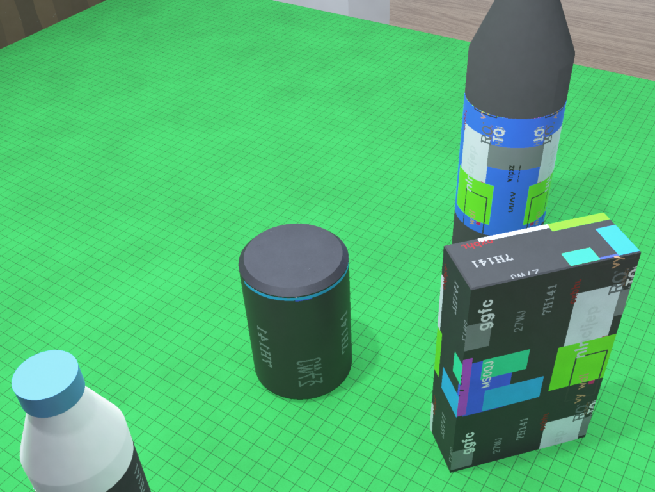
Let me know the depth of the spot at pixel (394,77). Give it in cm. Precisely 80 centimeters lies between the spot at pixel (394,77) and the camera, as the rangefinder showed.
80

